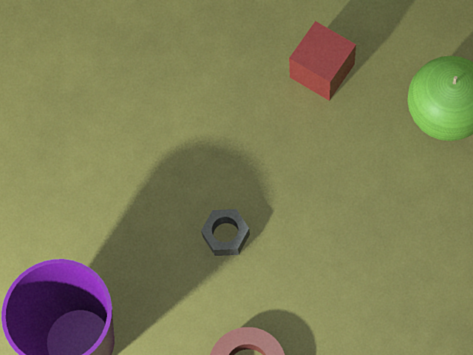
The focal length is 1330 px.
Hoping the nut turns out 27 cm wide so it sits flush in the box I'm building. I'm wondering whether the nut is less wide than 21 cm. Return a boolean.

true

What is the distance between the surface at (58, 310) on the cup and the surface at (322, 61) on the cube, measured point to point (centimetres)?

28 cm

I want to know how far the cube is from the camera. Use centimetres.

104 cm

